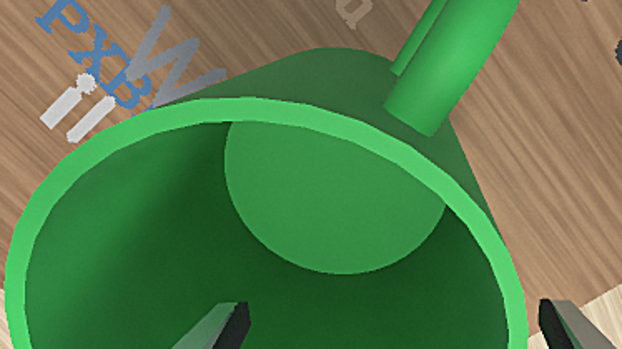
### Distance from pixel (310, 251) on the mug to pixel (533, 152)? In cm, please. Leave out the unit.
8.4

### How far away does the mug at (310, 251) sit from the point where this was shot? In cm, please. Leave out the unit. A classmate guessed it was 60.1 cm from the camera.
16.6

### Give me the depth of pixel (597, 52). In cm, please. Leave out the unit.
13

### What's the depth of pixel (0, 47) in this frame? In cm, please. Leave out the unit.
16.6

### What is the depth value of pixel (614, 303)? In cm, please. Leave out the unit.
15.5

